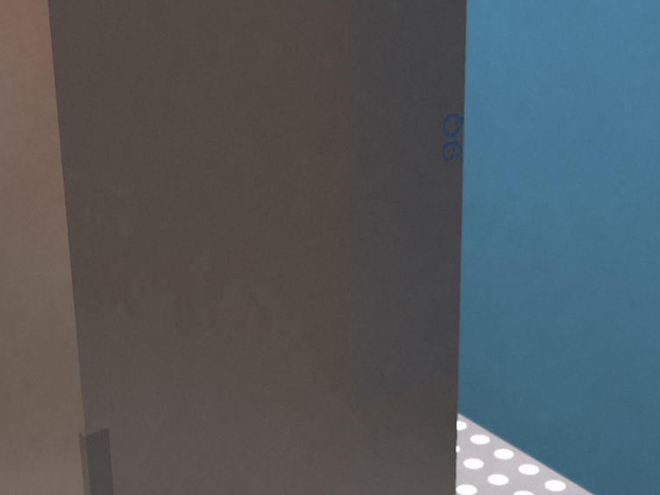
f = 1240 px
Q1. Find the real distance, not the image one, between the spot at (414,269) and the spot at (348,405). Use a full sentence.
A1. From the spot at (414,269) to the spot at (348,405) it is 2.4 cm.

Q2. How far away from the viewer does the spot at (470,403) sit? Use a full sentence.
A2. The z-distance from the camera to the spot at (470,403) is 62.8 cm.

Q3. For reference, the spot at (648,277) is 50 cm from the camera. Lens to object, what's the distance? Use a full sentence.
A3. Relative to the camera, the spot at (648,277) sits at a depth of 50 cm.

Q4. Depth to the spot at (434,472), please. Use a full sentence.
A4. Relative to the camera, the spot at (434,472) sits at a depth of 21 cm.

